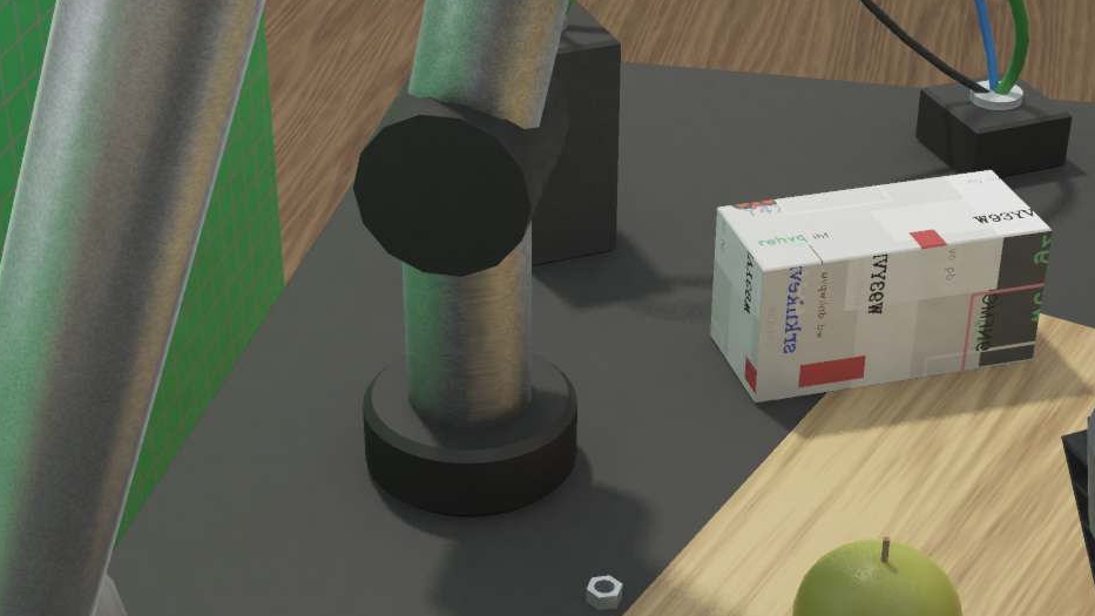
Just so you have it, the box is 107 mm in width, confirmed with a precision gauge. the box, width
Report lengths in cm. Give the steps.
Actual size ≈ 10.7 cm (given)
No estimate is needed, so the answer is 10.7 cm.
